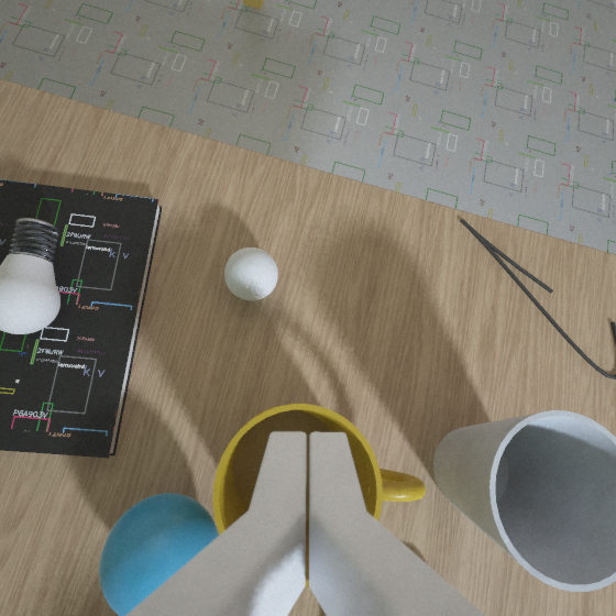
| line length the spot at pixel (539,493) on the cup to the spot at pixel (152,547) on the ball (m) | 0.246 |
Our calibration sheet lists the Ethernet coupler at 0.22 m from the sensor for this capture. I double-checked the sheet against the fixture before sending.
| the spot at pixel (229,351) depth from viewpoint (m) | 0.305 |
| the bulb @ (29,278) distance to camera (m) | 0.253 |
